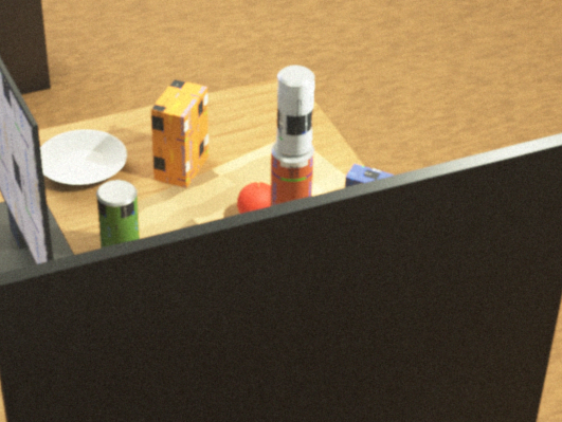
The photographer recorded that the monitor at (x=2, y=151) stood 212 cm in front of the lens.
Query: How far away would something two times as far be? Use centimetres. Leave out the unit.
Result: 424
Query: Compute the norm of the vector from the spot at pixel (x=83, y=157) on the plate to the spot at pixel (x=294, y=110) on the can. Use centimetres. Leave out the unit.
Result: 62
